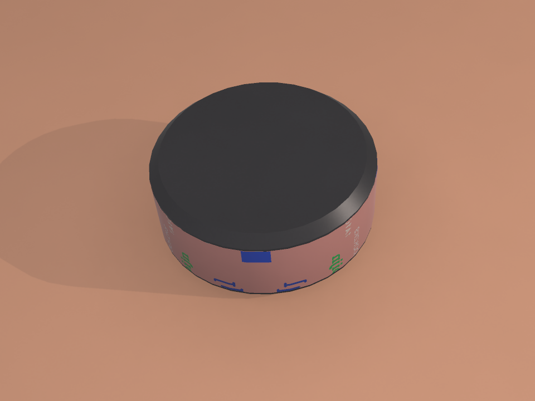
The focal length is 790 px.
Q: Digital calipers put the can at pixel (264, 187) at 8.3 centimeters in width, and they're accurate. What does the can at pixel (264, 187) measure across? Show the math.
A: Physical size = 8.3 cm (your figure)
Answer: 8.3 cm
